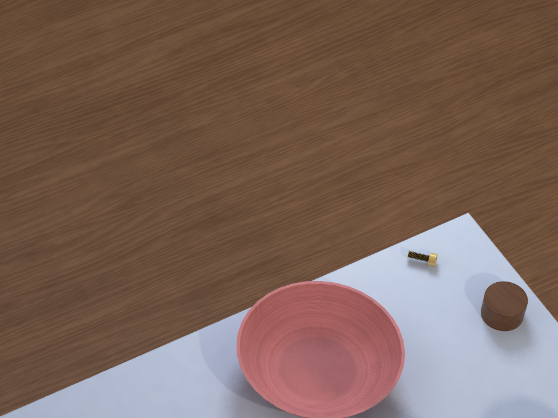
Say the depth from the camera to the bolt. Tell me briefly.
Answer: Roughly 1.83 metres.
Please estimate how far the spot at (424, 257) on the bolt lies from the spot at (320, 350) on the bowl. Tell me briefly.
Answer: ~0.15 metres
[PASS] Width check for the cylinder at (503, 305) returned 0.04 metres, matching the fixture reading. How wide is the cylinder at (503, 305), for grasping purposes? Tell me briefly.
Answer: Using the given value, 0.04 metres.
